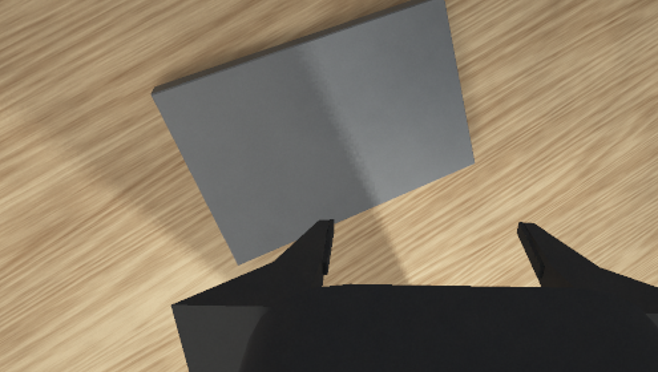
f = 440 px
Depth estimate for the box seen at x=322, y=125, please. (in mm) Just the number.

262

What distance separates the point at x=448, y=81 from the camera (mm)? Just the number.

270

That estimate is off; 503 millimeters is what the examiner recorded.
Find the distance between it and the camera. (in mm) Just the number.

503

